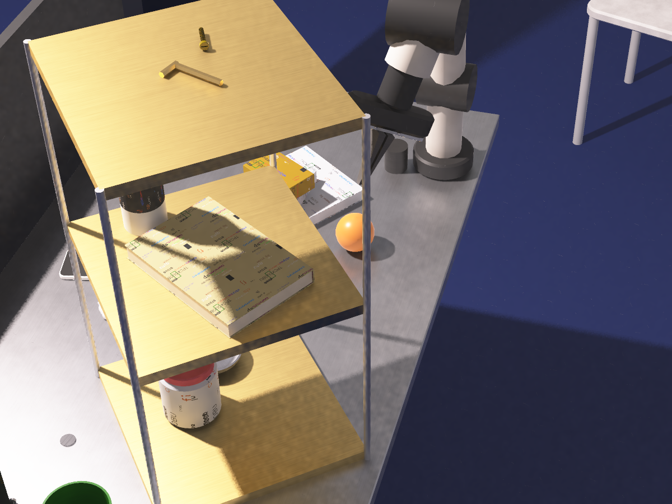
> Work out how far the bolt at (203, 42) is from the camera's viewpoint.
Around 1.47 meters.
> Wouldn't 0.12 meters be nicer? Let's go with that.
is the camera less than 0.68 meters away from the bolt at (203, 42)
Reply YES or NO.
NO.
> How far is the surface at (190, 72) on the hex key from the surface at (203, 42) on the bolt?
Around 0.06 meters.
